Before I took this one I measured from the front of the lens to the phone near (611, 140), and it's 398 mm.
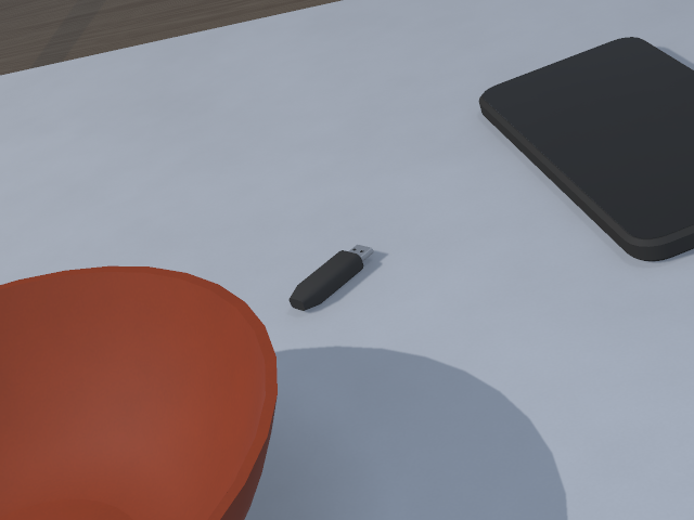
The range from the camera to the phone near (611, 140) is 398 mm.
